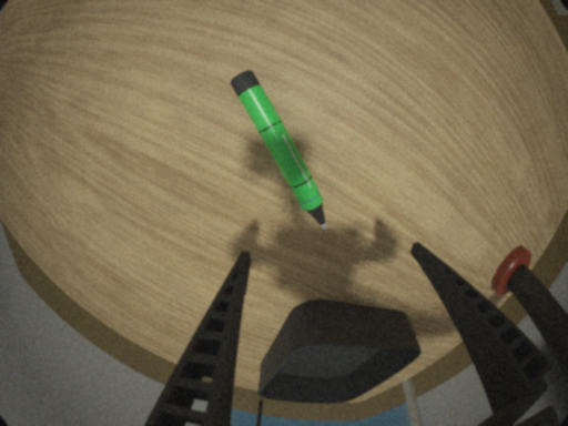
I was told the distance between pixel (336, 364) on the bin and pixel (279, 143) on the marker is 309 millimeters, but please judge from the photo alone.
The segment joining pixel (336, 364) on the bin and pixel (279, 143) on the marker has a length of 358 millimeters.
